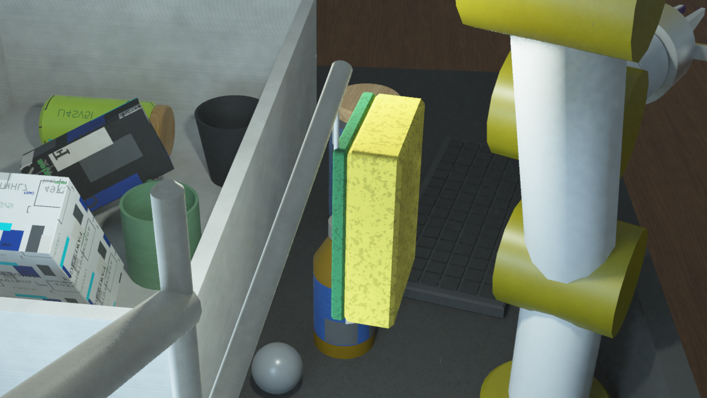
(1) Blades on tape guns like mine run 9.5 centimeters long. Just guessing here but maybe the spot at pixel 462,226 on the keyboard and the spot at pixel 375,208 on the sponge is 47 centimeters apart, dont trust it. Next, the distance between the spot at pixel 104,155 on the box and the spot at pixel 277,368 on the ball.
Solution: about 31.5 centimeters
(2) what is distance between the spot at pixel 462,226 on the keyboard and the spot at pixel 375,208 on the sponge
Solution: about 61 centimeters
